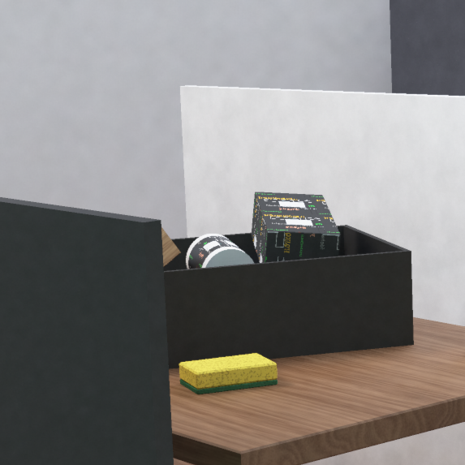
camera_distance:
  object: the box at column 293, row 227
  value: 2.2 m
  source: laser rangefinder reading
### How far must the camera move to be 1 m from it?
1.2 m.

